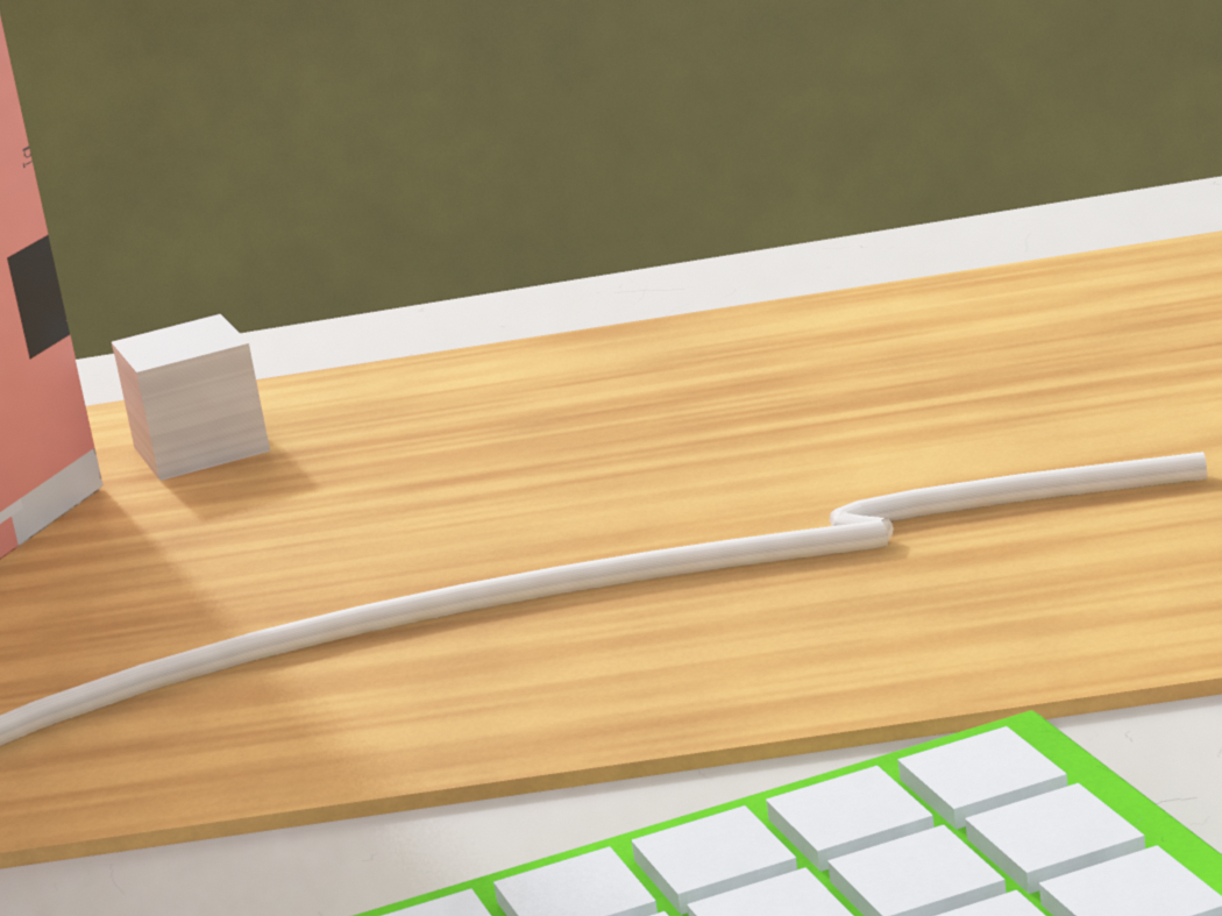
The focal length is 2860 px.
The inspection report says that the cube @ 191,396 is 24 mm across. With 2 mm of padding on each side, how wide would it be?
28 mm.
